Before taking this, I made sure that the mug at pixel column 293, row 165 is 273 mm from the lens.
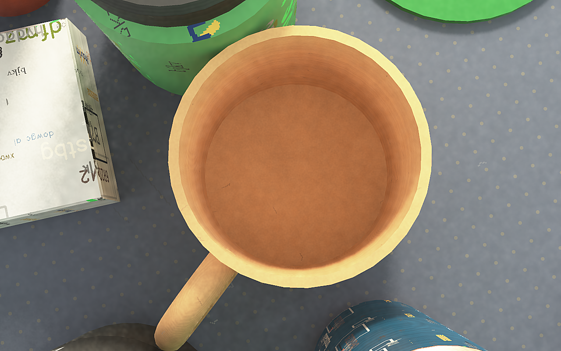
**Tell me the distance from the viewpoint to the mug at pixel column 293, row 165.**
273 mm

